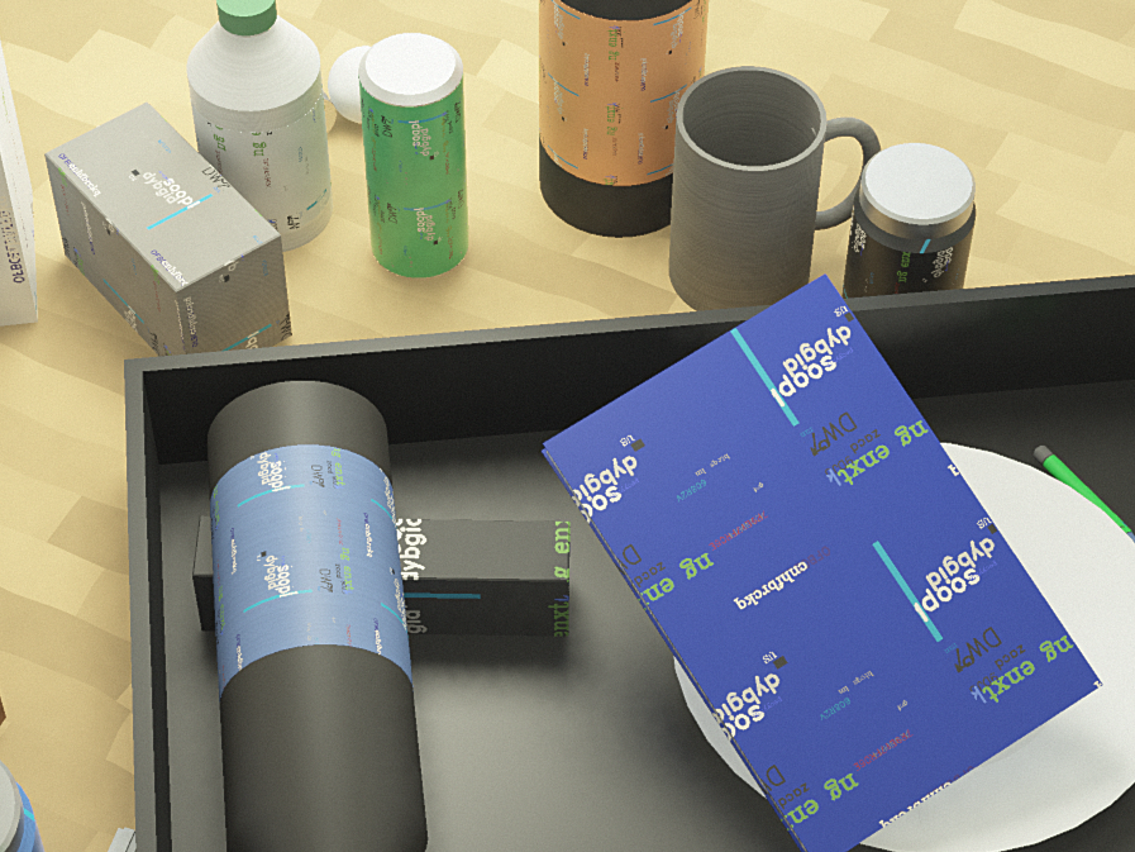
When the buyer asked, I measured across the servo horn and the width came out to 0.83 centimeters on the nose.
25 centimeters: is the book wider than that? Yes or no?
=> no
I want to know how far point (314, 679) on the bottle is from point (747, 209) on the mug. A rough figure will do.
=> roughly 36 centimeters
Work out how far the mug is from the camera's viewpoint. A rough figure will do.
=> roughly 136 centimeters
